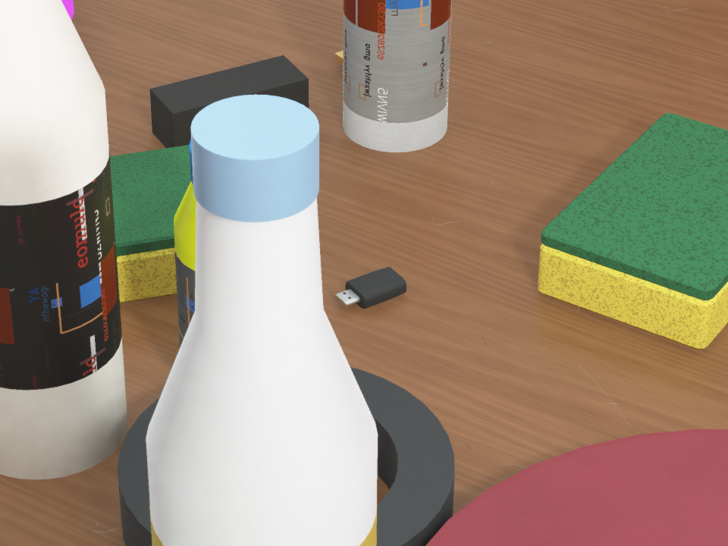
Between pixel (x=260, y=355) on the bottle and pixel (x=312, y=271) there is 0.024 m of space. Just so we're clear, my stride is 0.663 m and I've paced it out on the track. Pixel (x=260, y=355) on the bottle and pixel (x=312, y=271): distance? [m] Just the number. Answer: 0.024
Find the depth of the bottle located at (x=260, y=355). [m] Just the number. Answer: 0.507
